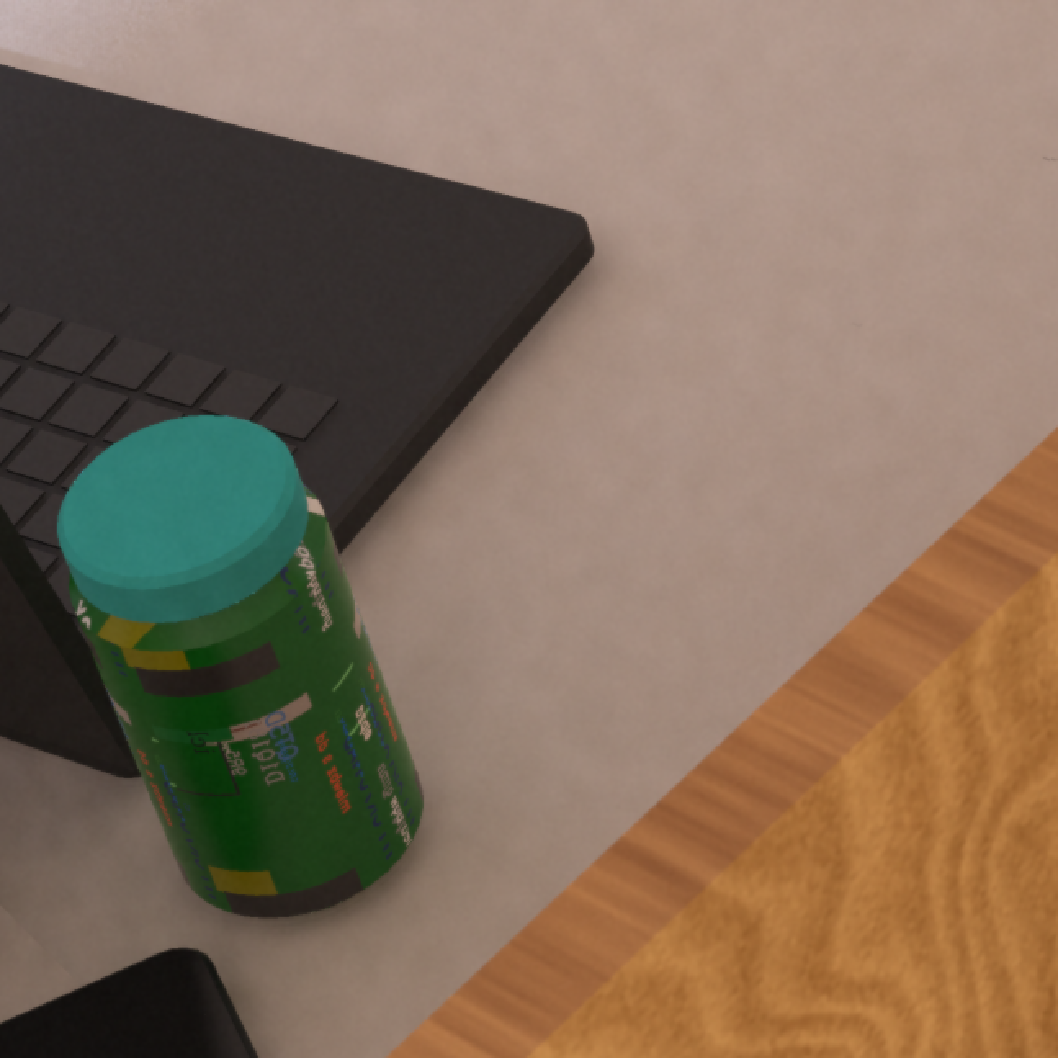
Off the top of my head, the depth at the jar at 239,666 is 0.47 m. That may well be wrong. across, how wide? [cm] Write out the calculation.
Depth ≈ 140.5 cm
Endpoints: (118, 715), (361, 618)
Span in the image = √((361 − 118)² + (715 − 618)²) = 262 px
Focal length ≈ 5950 px
Real span = depth × span in the image ÷ focal length = 140.5 × 262 ÷ 5950 = 6.2 cm
